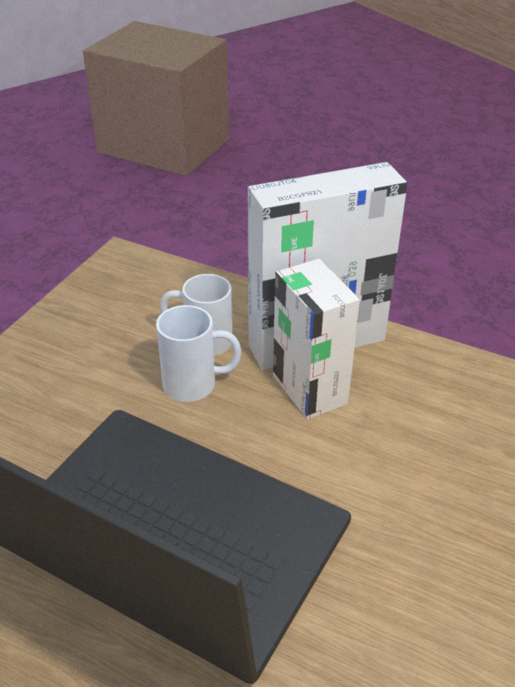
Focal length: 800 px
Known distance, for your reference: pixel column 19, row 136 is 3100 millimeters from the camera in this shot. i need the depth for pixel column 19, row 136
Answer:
According to the information above, 3100 millimeters.
